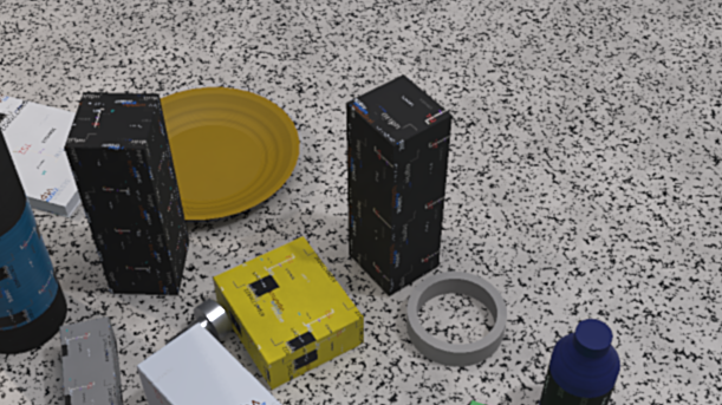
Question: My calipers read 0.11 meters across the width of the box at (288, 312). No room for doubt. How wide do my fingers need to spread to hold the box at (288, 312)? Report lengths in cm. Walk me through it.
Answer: Physical size = 11.0 cm (your figure)
There's nothing to calculate: the width is 11.0 cm.
